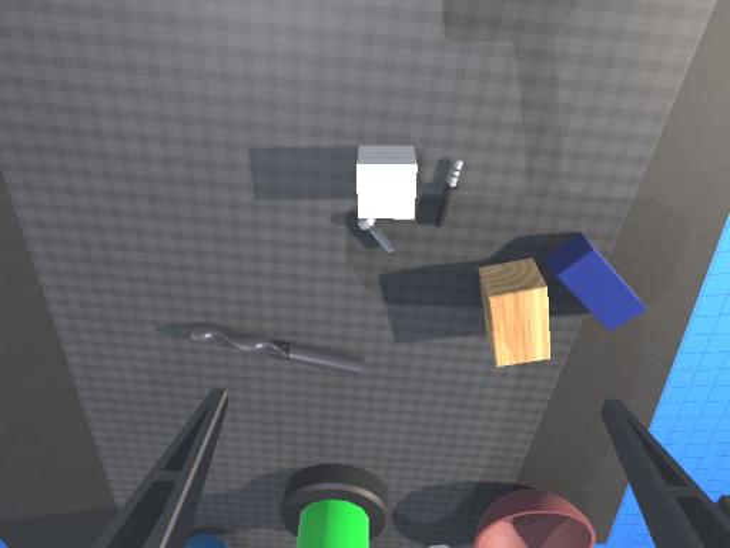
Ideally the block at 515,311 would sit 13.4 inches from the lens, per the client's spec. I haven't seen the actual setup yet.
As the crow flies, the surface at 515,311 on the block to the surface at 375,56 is 5.8 inches.
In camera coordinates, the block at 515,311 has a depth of 10.2 inches.
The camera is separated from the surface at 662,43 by 8.4 inches.
